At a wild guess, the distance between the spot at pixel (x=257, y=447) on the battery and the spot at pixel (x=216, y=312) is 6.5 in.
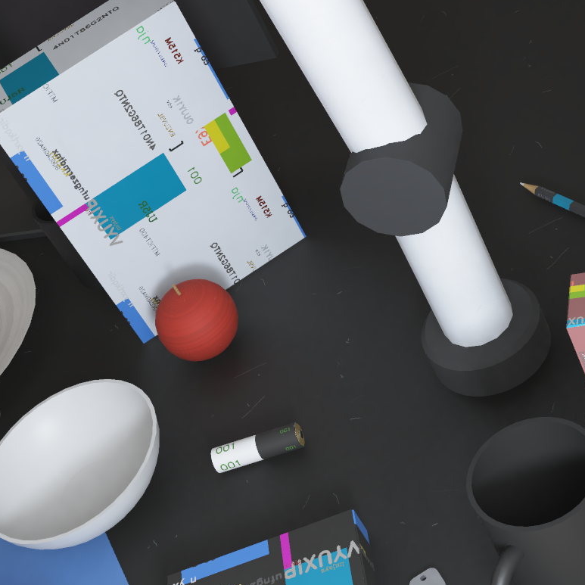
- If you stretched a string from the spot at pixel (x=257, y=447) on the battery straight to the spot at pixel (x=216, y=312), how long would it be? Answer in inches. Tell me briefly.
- 4.9 in
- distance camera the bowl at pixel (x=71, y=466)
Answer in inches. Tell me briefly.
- The bowl at pixel (x=71, y=466) sits about 39.1 in away.
